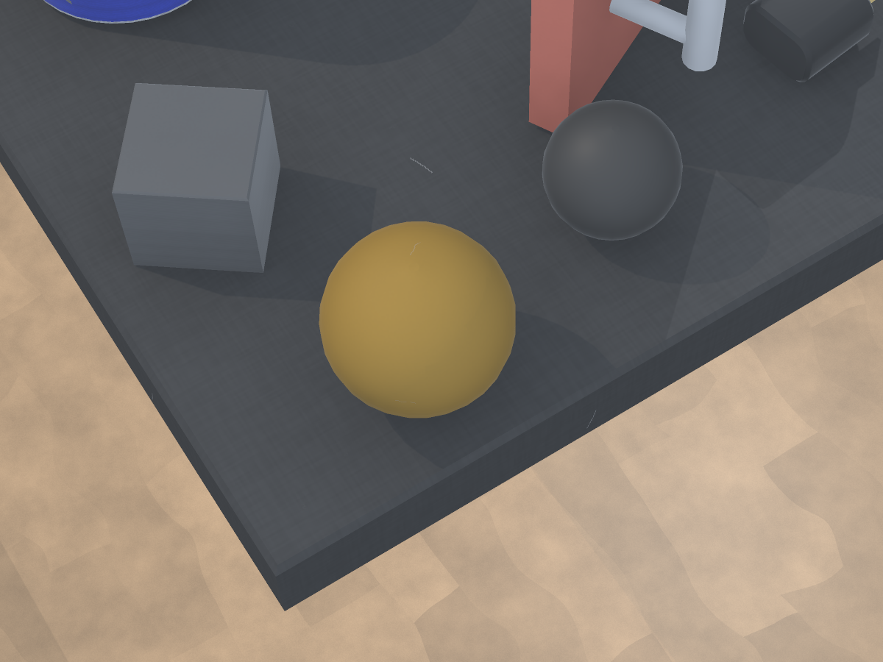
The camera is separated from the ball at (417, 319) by 52.3 centimeters.
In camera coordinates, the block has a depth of 56.3 centimeters.
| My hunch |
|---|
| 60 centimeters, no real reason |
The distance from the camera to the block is 56.3 centimeters.
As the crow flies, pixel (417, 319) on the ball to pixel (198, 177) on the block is 8.8 centimeters.
